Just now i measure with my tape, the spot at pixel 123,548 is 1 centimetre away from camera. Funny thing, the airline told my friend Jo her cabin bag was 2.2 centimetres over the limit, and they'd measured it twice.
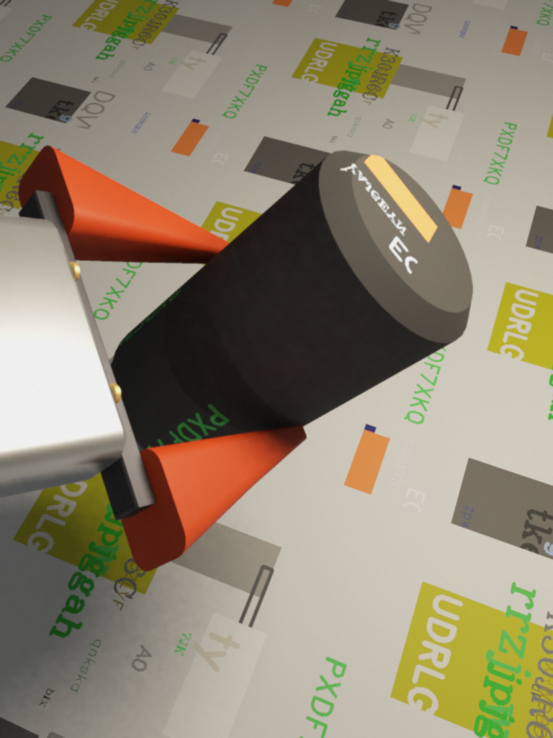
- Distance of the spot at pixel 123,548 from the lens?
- Roughly 36 centimetres. The 1 centimetre figure must have the wrong number or unit.
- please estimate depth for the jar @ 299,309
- 18 centimetres
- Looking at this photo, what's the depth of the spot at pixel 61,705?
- 32.1 centimetres
